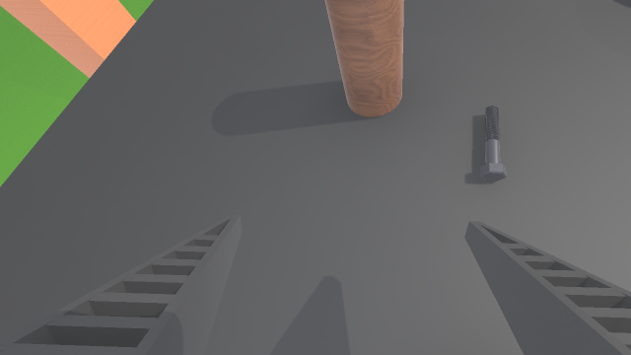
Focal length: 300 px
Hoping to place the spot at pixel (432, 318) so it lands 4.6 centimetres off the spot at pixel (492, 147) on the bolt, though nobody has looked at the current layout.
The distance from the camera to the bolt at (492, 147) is 14 centimetres.
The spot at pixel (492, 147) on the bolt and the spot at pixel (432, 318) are 8.2 centimetres apart.
